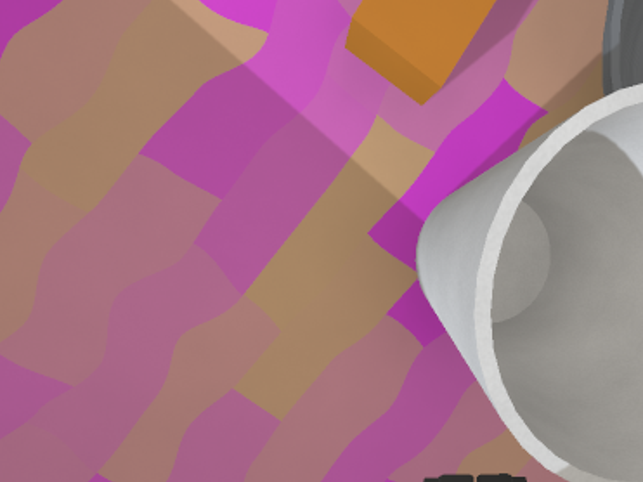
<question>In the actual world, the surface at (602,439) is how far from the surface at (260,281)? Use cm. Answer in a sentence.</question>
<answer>I get 12.3 centimeters.</answer>
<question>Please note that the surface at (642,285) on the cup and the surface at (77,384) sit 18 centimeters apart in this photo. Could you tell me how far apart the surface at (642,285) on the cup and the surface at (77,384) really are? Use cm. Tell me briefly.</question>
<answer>From what you told me, 18 centimeters.</answer>
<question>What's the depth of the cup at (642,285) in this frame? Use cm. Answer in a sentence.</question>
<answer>The depth is 13.5 centimeters.</answer>
